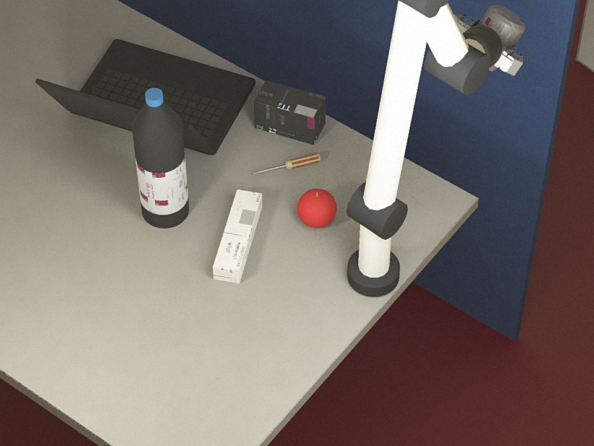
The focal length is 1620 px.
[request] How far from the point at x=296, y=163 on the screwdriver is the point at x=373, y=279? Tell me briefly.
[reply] 0.32m
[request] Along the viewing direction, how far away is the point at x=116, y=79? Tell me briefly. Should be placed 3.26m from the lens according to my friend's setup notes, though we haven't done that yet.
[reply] I'd estimate 3.21m.
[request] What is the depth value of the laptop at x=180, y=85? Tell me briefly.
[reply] About 3.2m.
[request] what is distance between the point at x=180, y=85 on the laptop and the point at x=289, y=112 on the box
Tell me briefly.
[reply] About 0.26m, straight-line.
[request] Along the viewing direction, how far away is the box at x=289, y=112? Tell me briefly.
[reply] Maybe 3.07m.
